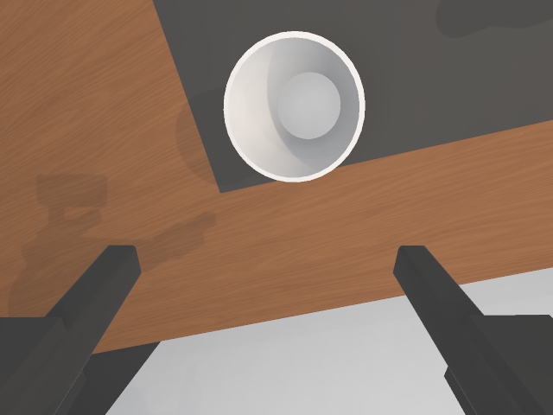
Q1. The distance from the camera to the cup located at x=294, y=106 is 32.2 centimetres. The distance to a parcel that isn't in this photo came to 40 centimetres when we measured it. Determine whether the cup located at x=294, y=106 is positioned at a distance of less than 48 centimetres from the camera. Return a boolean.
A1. true

